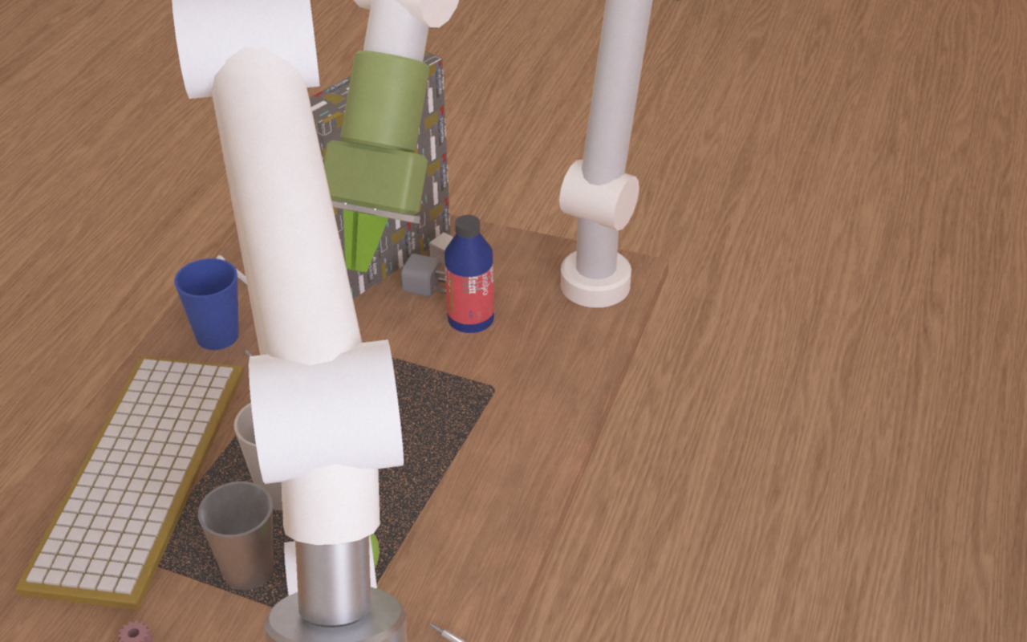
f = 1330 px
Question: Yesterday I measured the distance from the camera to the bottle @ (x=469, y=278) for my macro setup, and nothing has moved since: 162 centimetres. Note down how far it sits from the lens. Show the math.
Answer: Distance from the camera ≈ 162.0 cm (your figure)
There's nothing to calculate: the depth is 162.0 cm.
